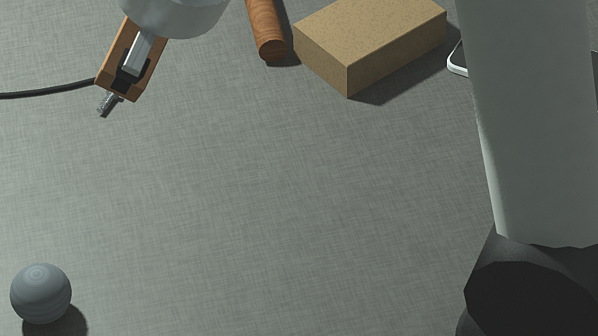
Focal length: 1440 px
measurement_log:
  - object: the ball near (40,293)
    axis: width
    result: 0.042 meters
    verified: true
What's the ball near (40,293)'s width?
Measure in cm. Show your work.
Physical span ≈ 4.2 cm (your figure)
There's nothing to calculate: the width is 4.2 cm.
